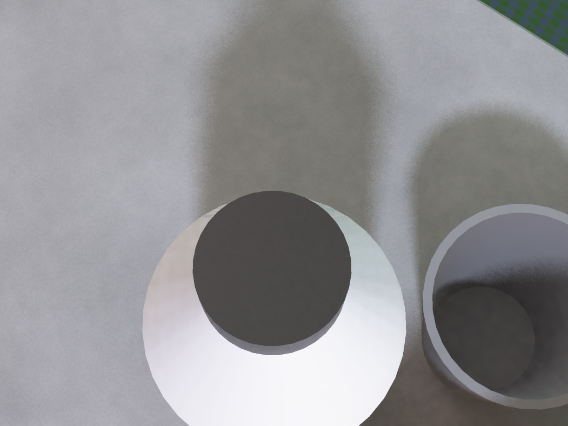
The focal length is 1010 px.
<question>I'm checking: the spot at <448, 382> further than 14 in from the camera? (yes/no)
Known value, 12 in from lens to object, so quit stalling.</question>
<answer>No.</answer>
